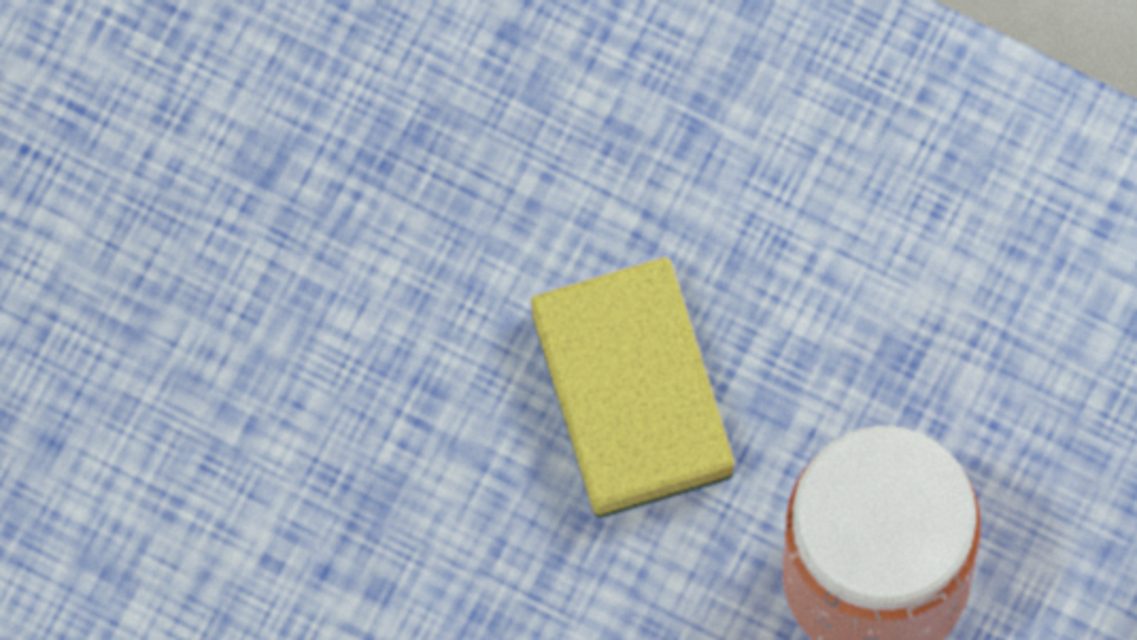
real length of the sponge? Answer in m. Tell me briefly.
Maybe 0.09 metres.
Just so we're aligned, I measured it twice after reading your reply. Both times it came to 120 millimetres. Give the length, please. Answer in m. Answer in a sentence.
You said it's 0.12 metres.
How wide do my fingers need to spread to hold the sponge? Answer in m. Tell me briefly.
0.07 metres
